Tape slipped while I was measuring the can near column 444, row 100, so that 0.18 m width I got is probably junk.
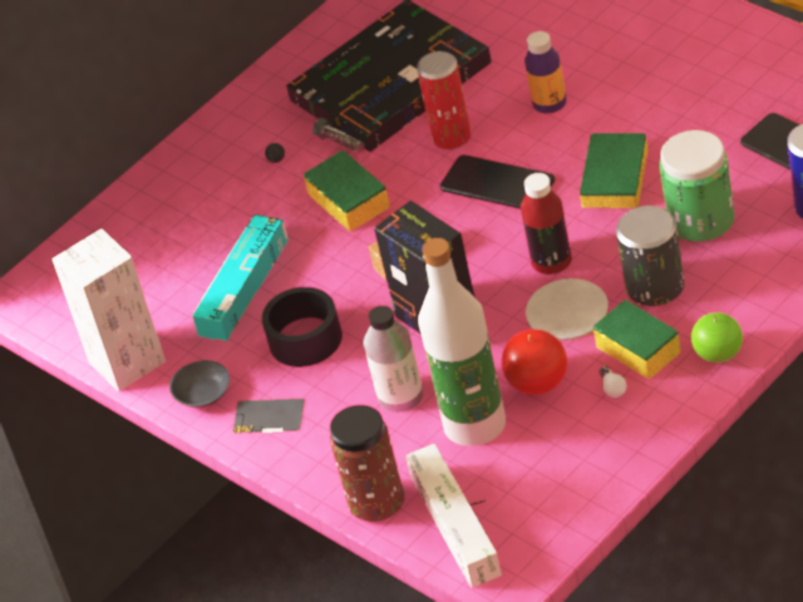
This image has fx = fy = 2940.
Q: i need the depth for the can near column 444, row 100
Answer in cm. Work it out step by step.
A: Physical span: about 5.3 cm
Edge pixels: (424, 104), (463, 96)
Apparent span = sqrt((463 - 424)^2 + (104 - 96)^2) = 40 px
Distance = focal length * physical span / apparent span = 2940 * 5.3 / 40 = 389.6 cm
